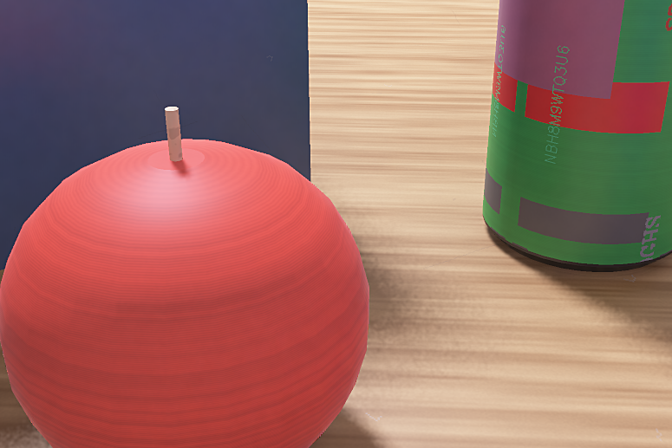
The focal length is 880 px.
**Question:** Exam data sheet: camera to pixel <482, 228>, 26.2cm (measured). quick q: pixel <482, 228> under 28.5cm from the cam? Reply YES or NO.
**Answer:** YES

